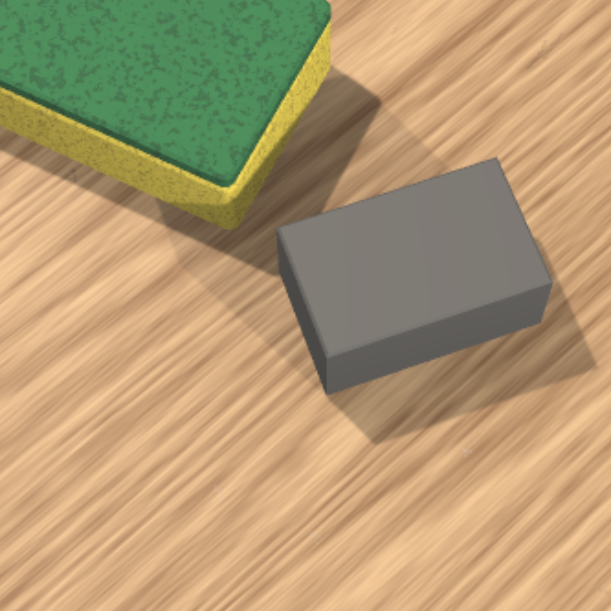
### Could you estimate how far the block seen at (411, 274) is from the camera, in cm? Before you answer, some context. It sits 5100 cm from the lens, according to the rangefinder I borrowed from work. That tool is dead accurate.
5100 cm can't be right. It looks like about 41 cm.

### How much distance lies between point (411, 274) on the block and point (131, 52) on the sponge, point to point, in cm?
about 9.2 cm

